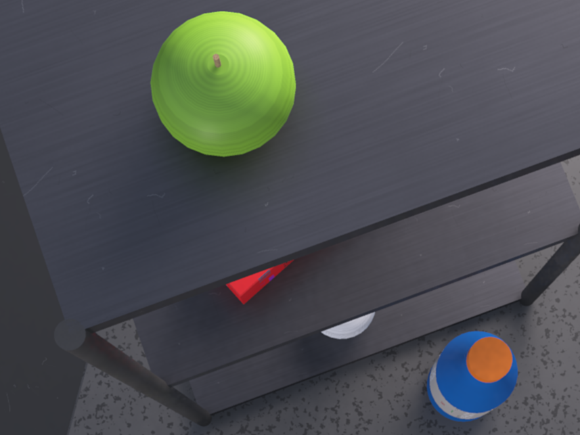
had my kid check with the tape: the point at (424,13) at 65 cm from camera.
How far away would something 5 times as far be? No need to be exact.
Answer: That would be 325 cm.
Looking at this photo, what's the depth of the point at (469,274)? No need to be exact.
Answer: The depth is 93 cm.
